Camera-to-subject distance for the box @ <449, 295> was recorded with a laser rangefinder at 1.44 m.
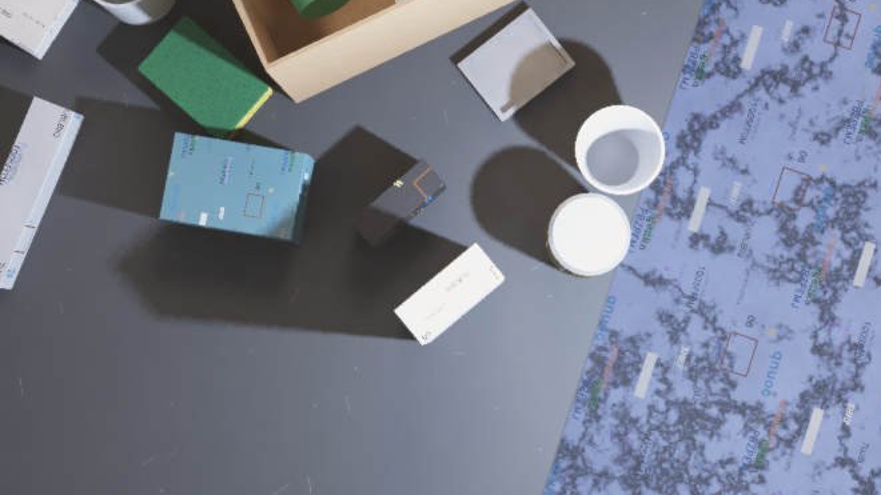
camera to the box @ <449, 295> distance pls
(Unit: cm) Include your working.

Distance = 144.0 cm (your figure)
So the depth is 144.0 cm.
